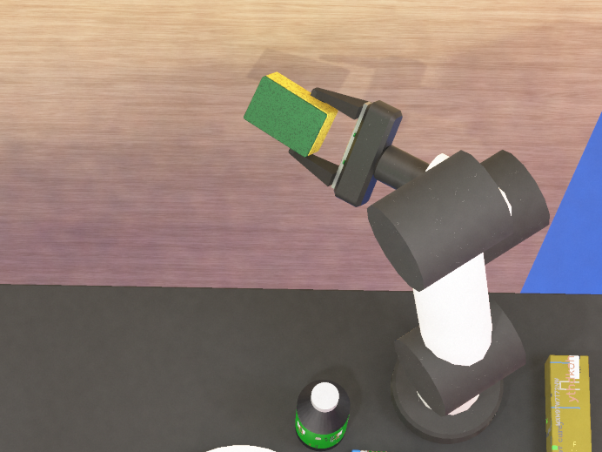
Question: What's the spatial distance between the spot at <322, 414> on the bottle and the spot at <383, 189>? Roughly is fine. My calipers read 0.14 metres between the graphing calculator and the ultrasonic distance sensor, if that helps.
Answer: As the crow flies, the spot at <322, 414> on the bottle to the spot at <383, 189> is 0.6 metres.

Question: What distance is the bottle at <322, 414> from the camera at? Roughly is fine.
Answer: The depth of the bottle at <322, 414> is 2 metres.

